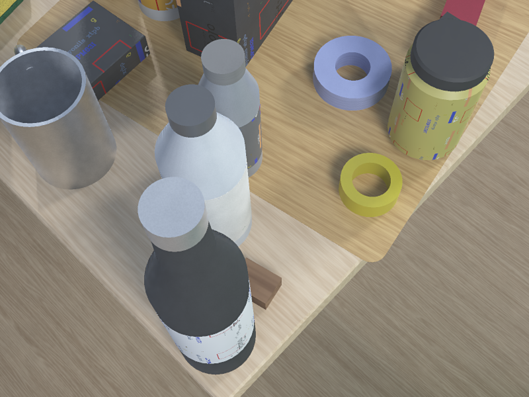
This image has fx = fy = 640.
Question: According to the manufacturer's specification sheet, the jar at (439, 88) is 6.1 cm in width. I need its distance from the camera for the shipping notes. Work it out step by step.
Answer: Physical size = 6.1 cm (your figure)
Endpoints: (402, 71), (475, 106)
Apparent size = √((475 - 402)² + (106 - 71)²) = 81 px
Distance from the camera = focal length · physical size / apparent size = 640 · 6.1 / 81 = 48.2 cm
